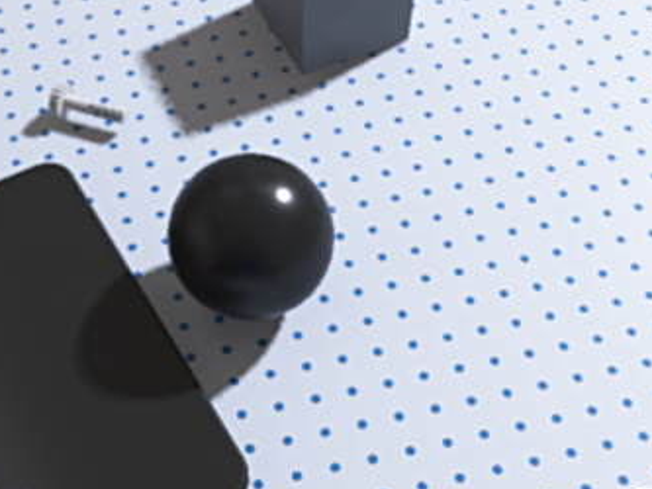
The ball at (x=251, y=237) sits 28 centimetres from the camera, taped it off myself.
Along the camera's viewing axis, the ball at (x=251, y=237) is 28 centimetres out.
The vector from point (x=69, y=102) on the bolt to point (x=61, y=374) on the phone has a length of 11.4 centimetres.
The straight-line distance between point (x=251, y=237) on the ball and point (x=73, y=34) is 16.2 centimetres.
